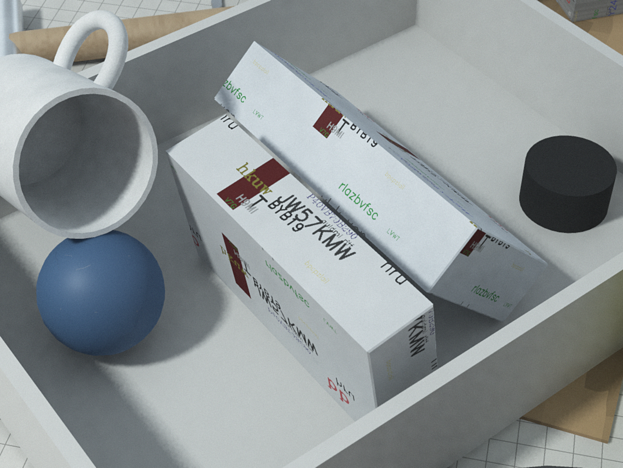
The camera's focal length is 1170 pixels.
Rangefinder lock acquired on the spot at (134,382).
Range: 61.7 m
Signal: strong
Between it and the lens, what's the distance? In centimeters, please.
That 61.7 m doesn't fit this picture. I'd estimate 61.7 cm.
